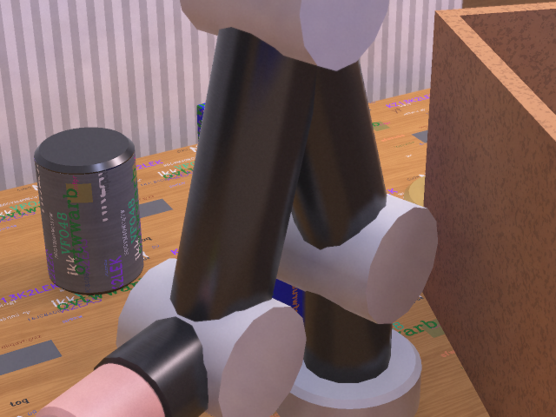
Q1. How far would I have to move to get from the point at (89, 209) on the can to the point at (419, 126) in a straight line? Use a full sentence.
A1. The distance from the point at (89, 209) on the can to the point at (419, 126) is 41.7 cm.

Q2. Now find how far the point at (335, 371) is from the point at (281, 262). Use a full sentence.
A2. In the real scene, the point at (281, 262) and the point at (335, 371) are separated by 7.9 cm, point to point.

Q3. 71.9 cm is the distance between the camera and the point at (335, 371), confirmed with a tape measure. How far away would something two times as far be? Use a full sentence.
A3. That would be 143.8 cm.

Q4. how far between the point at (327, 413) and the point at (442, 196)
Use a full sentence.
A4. Between the point at (327, 413) and the point at (442, 196), the distance is 18.3 cm.

